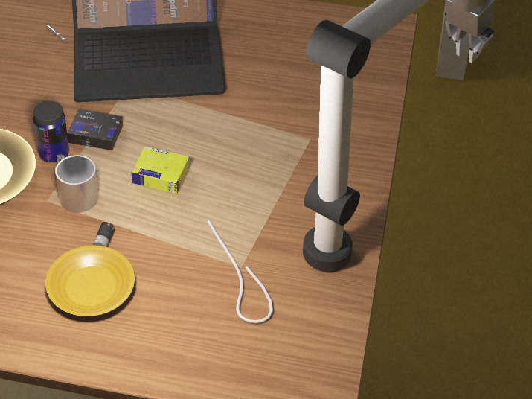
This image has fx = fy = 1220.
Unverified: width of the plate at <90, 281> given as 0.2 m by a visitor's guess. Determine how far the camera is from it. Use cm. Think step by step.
Actual size: about 15.5 cm
Edge pixels: (45, 281), (134, 281)
Apparent size = 134 - 45 = 89 px
Depth = focal length * actual size / apparent size = 1220 * 15.5 / 89 = 212.5 cm
